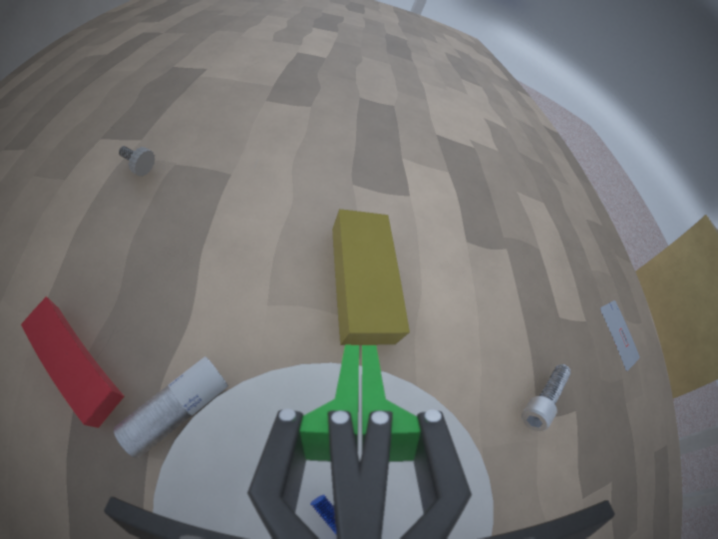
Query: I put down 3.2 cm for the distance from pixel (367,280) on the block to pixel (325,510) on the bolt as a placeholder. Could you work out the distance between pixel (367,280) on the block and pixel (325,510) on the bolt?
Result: 13.8 cm.
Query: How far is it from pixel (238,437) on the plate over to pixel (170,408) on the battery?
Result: 3.9 cm.
